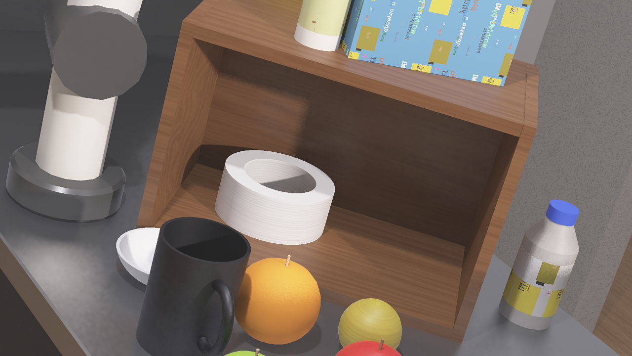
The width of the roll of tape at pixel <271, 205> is 11.3 centimetres.
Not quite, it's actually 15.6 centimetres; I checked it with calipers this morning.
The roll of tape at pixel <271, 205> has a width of 15.6 centimetres.
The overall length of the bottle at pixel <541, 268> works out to 18.2 centimetres.
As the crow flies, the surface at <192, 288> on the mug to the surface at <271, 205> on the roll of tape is 34.1 centimetres.
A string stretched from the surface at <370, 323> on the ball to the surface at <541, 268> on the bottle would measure 31.7 centimetres.
